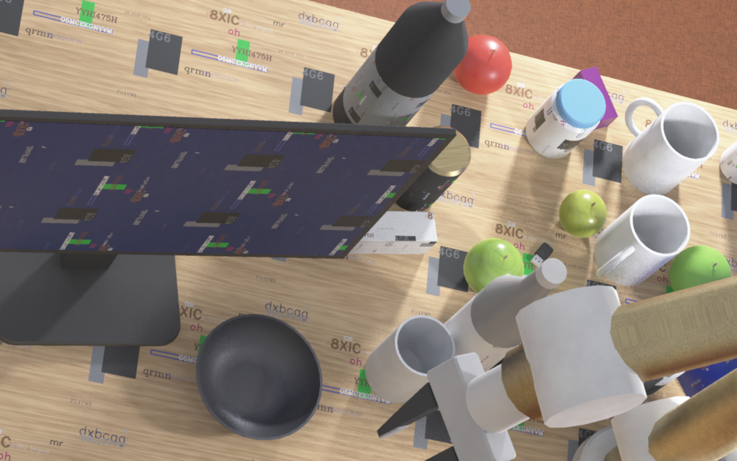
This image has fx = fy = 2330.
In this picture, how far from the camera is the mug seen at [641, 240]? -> Roughly 9.7 feet.
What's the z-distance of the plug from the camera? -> Roughly 9.5 feet.
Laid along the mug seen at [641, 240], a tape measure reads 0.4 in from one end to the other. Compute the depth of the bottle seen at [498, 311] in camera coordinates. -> Roughly 8.6 feet.
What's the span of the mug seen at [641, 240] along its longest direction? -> It looks closer to 0.4 feet, so I'd double-check that 0.4 in.
